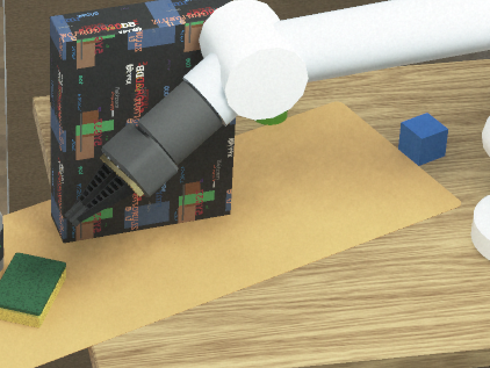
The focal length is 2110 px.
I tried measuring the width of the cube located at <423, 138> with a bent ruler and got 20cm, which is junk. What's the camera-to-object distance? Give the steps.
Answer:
Actual size ~ 6.4 cm
Endpoints: (398, 148), (447, 130)
Size in the image = sqrt((447 - 398)**2 + (148 - 130)**2) = 52 px
Distance = focal length * actual size / size in the image = 2110 * 6.4 / 52 = 259.7 cm
